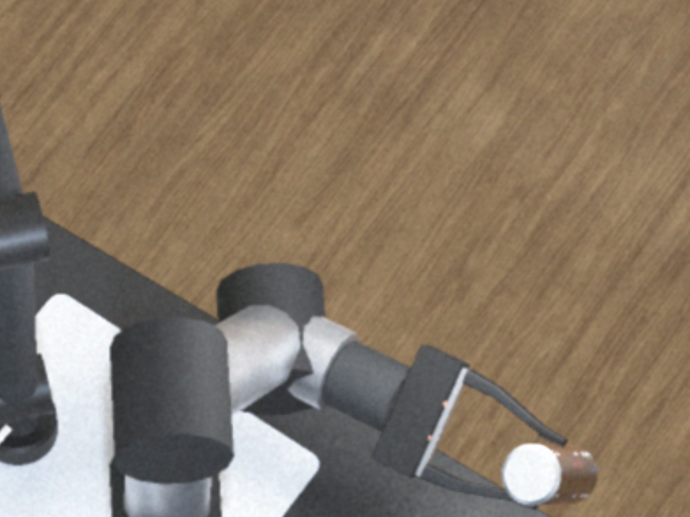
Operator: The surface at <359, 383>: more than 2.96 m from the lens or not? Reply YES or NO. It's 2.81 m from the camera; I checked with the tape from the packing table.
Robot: NO
